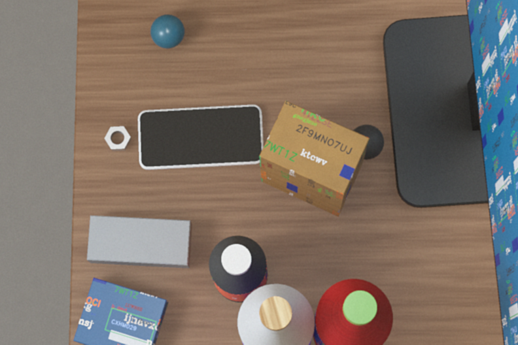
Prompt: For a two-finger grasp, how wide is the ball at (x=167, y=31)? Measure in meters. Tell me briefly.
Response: Edge to edge, the ball at (x=167, y=31) spans 0.04 meters.

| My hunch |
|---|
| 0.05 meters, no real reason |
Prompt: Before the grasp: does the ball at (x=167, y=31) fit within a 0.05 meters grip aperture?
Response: Yes

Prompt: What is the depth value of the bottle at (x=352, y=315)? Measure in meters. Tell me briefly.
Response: In camera coordinates, the bottle at (x=352, y=315) has a depth of 1.35 meters.

